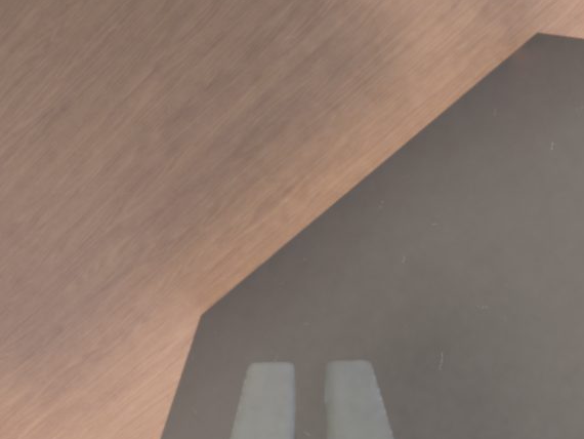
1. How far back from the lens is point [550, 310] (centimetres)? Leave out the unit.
40.7
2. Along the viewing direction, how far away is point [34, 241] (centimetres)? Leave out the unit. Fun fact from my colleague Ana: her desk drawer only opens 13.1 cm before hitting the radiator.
101.6
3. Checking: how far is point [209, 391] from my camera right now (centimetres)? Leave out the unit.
75.5
